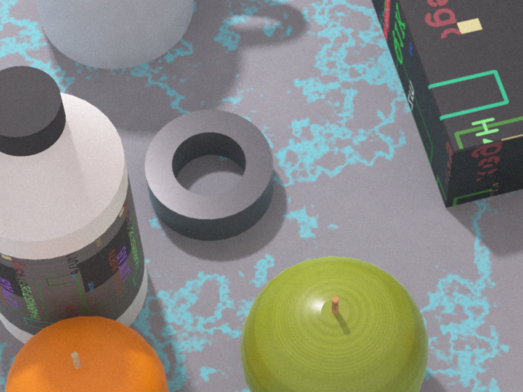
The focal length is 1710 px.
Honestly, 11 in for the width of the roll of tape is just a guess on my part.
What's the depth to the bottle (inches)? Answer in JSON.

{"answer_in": 24.5}

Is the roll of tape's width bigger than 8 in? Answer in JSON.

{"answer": false}

